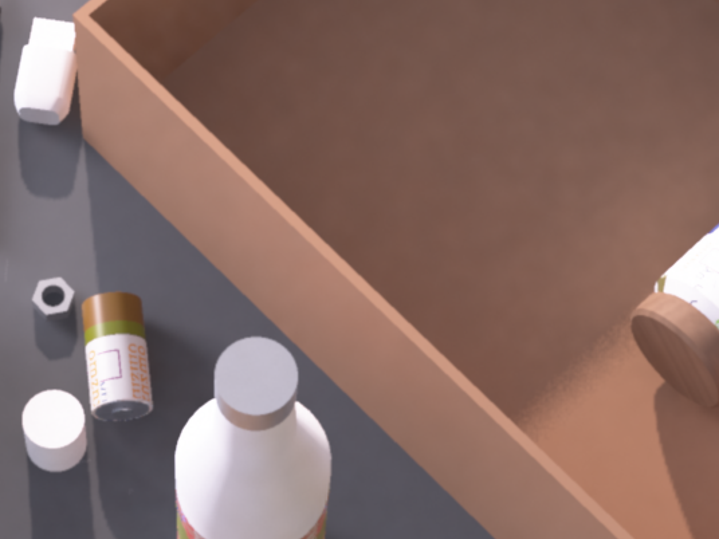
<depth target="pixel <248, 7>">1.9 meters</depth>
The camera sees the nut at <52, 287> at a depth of 1.83 meters.
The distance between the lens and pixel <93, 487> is 1.79 meters.
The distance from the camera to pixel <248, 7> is 1.9 meters.
